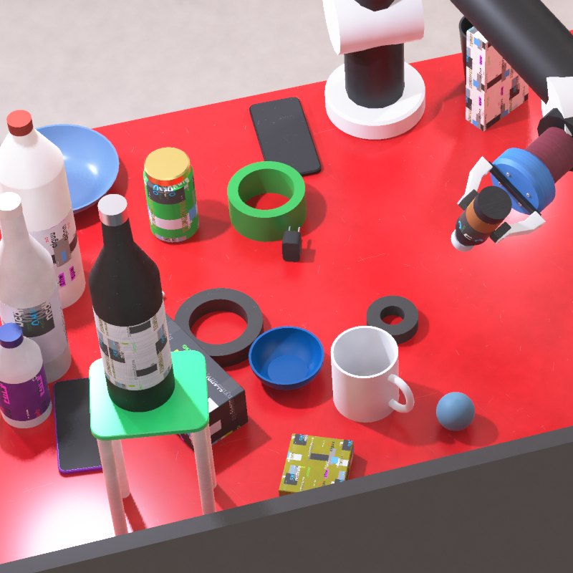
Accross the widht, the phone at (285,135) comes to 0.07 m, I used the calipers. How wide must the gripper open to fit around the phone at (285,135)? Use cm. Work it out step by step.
Real span ≈ 7.0 cm (as stated)
So the width is 7.0 cm.
